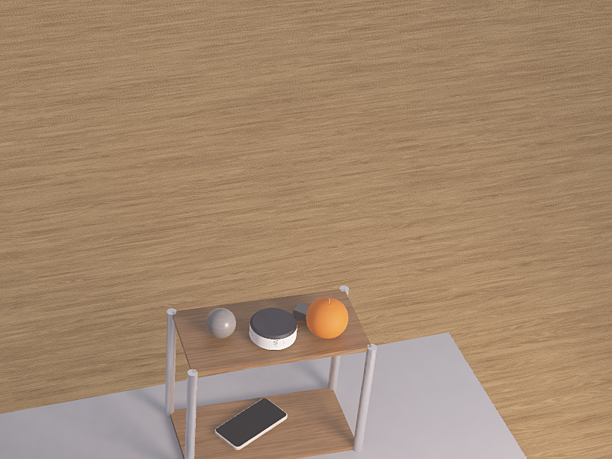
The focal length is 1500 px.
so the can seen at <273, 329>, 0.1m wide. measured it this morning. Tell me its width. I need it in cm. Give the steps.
Physical size ≈ 10.0 cm (given)
So the width is 10.0 cm.
